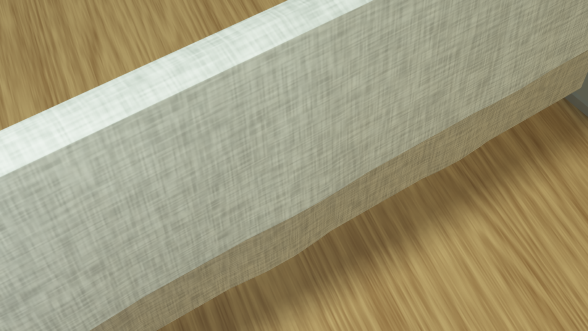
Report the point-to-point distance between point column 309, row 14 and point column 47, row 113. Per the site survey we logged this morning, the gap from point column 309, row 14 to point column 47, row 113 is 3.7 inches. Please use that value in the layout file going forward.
3.7 inches
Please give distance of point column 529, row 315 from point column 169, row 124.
11.9 inches
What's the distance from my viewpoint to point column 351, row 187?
16.4 inches
